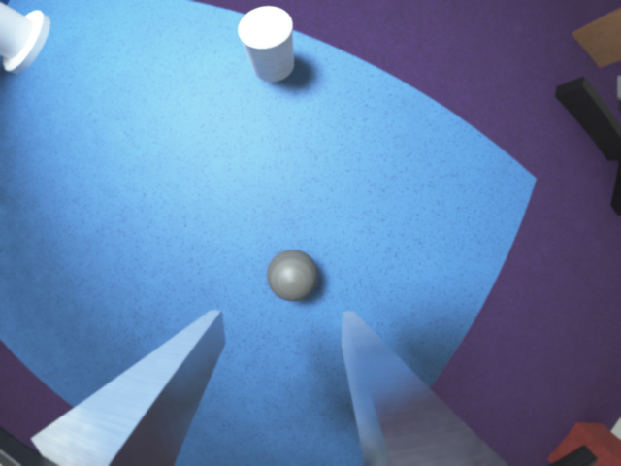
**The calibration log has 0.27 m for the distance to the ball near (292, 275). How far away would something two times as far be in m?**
0.54 m

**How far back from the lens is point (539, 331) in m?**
1.585 m

